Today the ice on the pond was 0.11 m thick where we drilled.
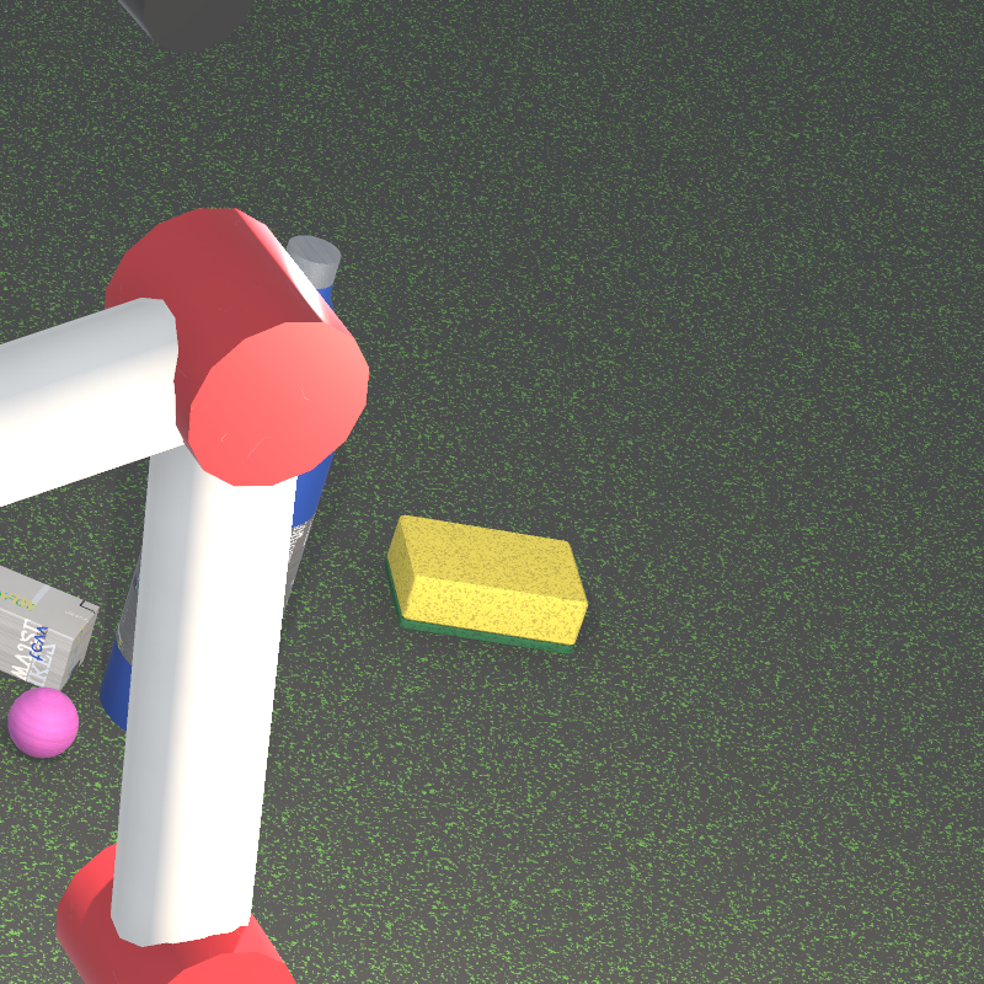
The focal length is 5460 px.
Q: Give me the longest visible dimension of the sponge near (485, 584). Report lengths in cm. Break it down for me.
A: Depth ≈ 330.2 cm
Opposite edges: (386, 568), (587, 601)
Size in the image = √((587 - 386)² + (601 - 568)²) = 204 px
True size = depth · size in the image / focal length = 330.2 · 204 / 5460 = 12.3 cm
